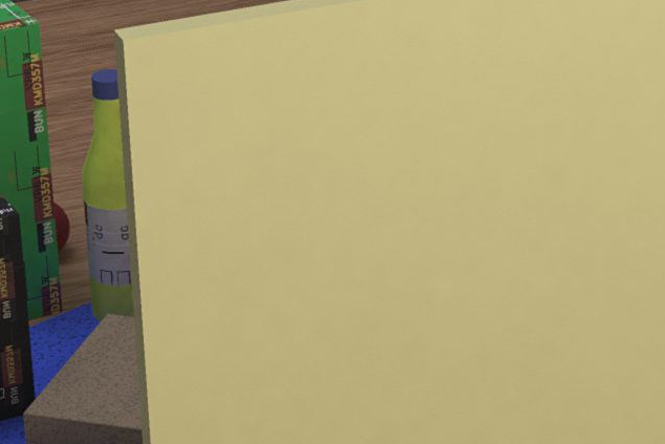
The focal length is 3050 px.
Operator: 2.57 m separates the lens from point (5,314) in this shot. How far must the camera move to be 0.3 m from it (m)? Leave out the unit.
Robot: 2.27
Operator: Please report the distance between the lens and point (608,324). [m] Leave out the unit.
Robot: 2.17
